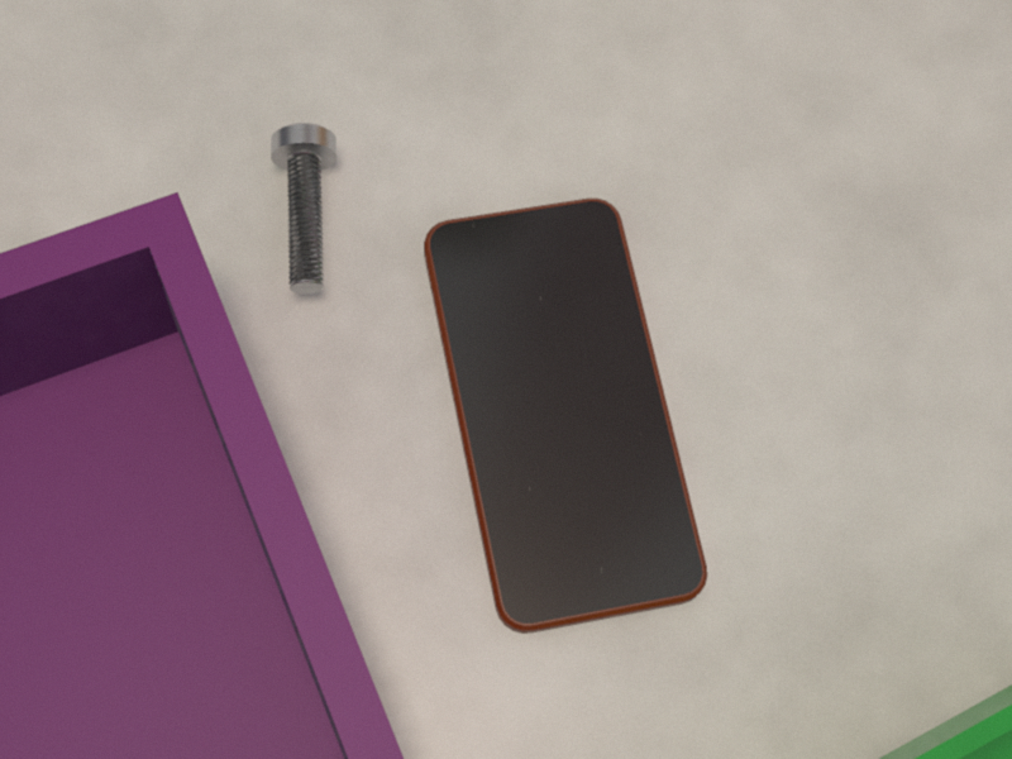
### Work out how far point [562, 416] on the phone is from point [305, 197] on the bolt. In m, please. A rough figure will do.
0.11 metres

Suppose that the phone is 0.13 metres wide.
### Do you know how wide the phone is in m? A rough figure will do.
0.13 metres

